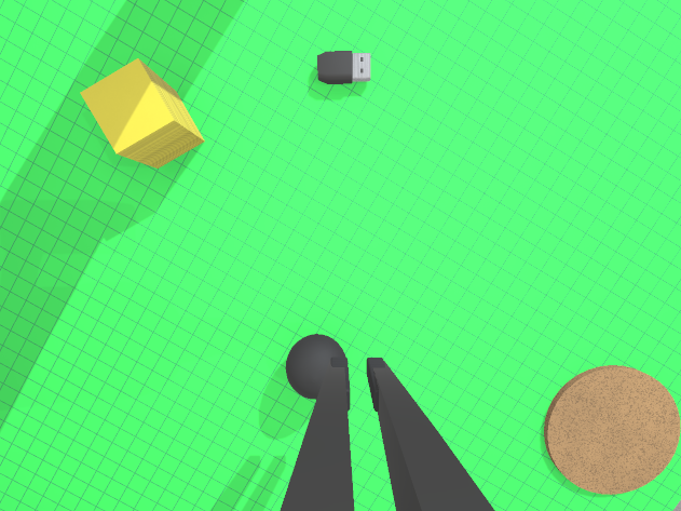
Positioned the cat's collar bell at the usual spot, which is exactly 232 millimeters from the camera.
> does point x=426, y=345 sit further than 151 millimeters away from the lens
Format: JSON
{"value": true}
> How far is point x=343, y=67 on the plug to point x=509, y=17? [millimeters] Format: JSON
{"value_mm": 117}
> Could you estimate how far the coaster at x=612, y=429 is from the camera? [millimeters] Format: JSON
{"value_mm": 214}
